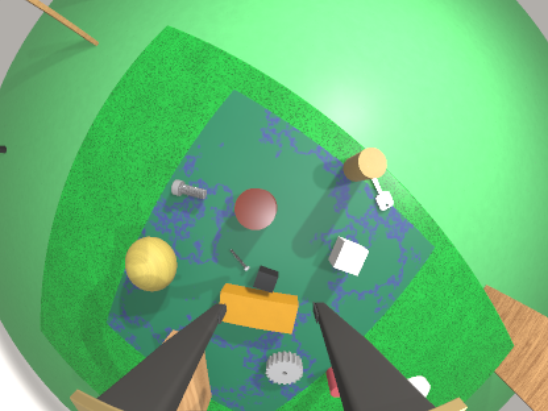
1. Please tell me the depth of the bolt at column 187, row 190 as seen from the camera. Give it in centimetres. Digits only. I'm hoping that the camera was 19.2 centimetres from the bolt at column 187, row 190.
25
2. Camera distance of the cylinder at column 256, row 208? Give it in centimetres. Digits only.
22.9
